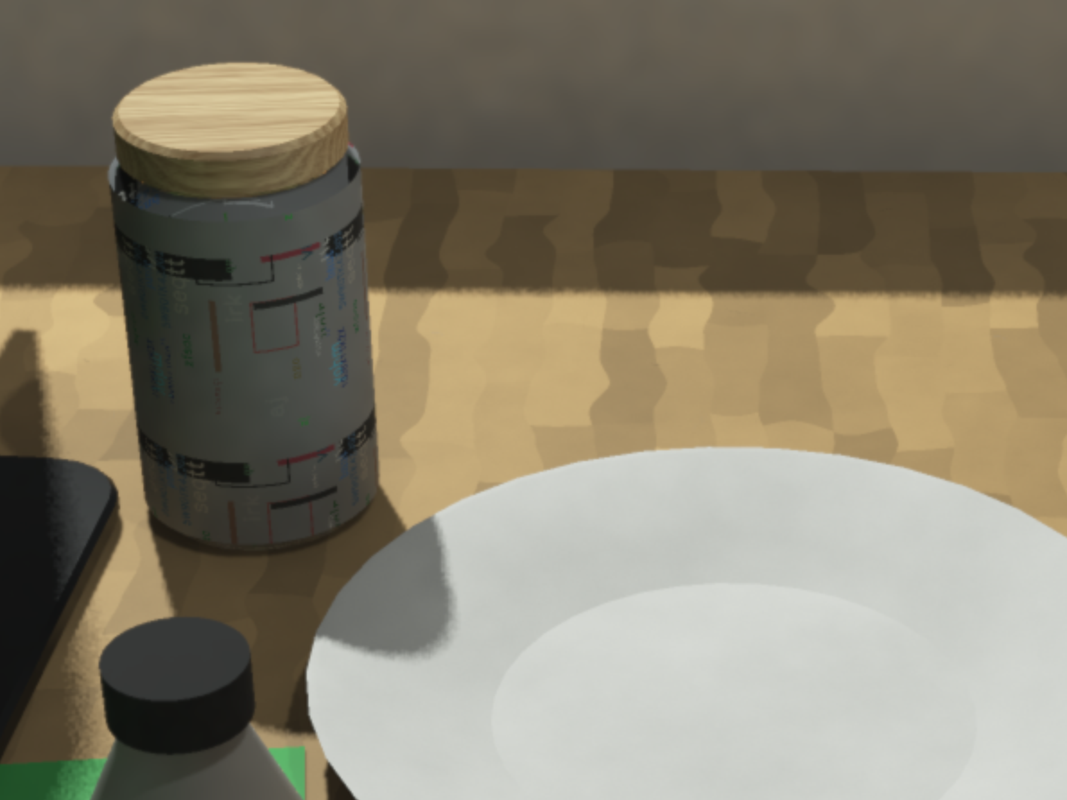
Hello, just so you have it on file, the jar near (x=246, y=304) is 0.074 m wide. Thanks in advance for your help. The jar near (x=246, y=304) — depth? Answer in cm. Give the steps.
Real size ≈ 7.4 cm (from the question)
Endpoints: (126, 319), (367, 293)
Size in pixels = √((367 - 126)² + (319 - 293)²) = 242 px
Focal length ≈ 3010 px
Depth = focal length × real size / size in pixels = 3010 × 7.4 / 242 = 92.0 cm
